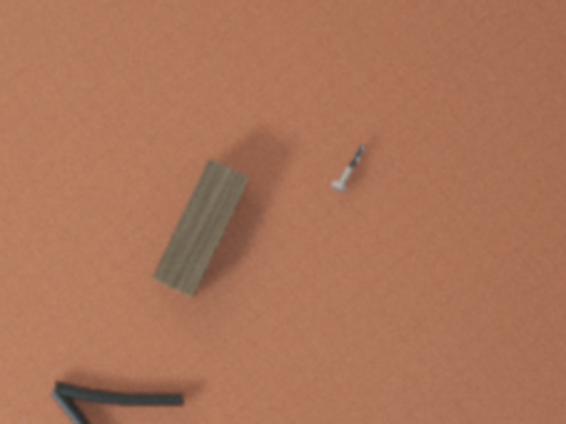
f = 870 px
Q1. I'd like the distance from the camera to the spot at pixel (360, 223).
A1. Approx. 41.6 cm

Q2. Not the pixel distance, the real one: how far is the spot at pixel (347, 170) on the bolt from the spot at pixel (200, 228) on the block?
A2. Approx. 7.5 cm

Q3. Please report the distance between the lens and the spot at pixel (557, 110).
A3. Approx. 43.6 cm

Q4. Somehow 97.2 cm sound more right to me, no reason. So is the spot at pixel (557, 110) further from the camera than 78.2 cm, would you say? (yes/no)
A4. No

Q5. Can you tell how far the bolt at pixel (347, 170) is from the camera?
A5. Approx. 41.5 cm

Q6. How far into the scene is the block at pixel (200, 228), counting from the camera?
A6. Approx. 39.4 cm

